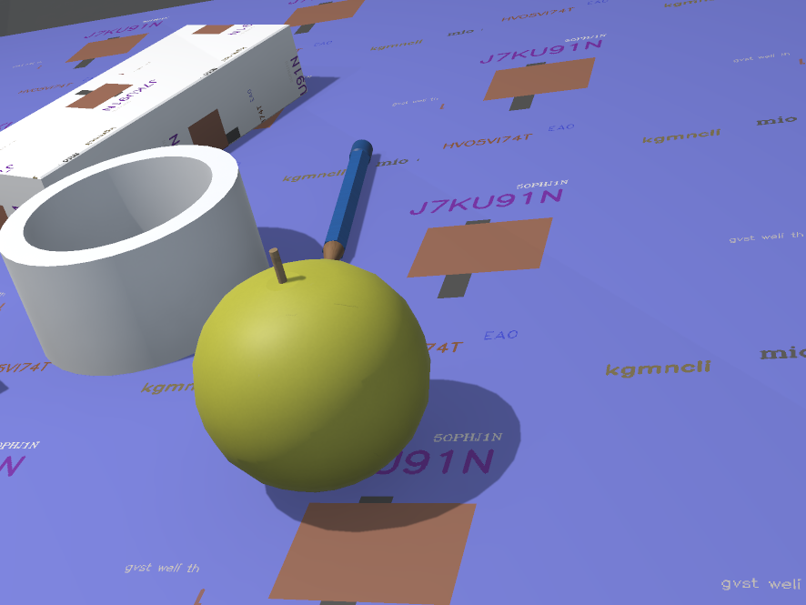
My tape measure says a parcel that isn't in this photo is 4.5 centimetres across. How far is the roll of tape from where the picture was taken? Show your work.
Real size ≈ 9.2 cm
Endpoints: (21, 300), (254, 222)
Apparent size = √((254 − 21)² + (300 − 222)²) = 246 px
Focal length ≈ 1190 px
Depth = focal length × real size ÷ apparent size = 1190 × 9.2 ÷ 246 = 44.5 cm
